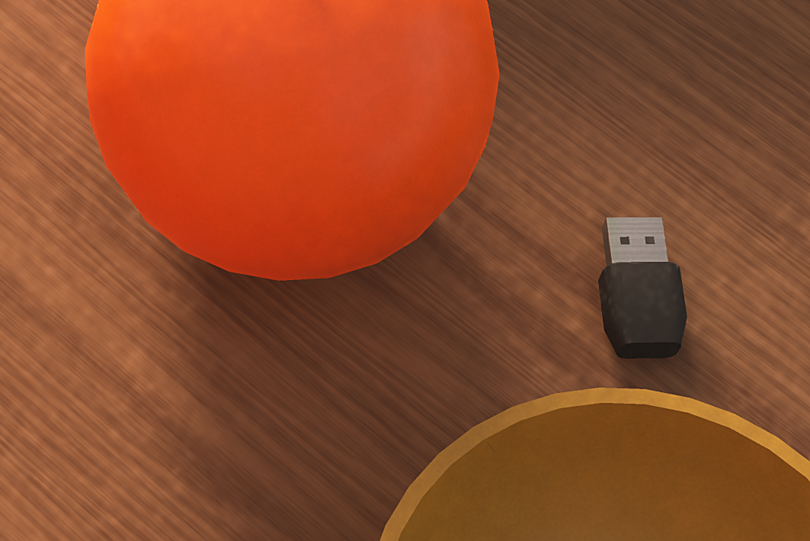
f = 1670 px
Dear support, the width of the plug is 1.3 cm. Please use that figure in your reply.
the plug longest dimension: 2.4 cm
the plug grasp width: 1.3 cm
